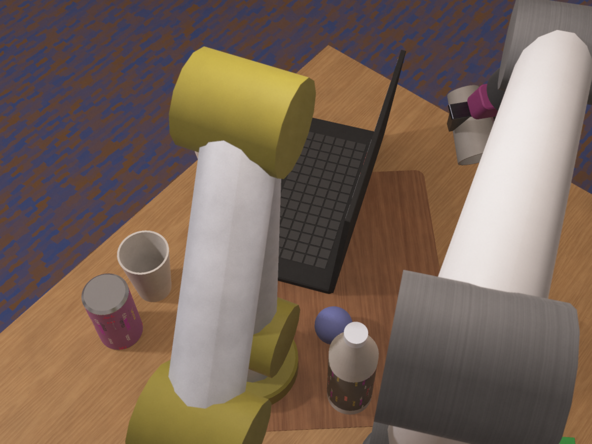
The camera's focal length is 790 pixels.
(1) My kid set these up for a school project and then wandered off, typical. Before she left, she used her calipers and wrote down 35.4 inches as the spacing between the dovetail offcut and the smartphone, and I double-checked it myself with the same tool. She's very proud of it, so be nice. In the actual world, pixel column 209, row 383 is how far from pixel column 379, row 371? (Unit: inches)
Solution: roughly 18.3 inches
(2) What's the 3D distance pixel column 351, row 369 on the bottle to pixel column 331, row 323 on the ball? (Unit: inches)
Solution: roughly 5.8 inches
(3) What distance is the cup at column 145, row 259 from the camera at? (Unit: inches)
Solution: roughly 48.2 inches
